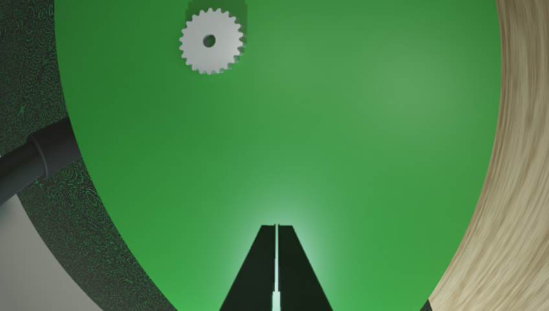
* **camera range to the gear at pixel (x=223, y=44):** 14.6 centimeters
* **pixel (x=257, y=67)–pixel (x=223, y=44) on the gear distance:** 3.3 centimeters
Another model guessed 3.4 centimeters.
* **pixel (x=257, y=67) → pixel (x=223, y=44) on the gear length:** 3.3 centimeters
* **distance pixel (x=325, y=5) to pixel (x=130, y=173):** 26.6 centimeters
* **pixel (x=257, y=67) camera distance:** 16.3 centimeters
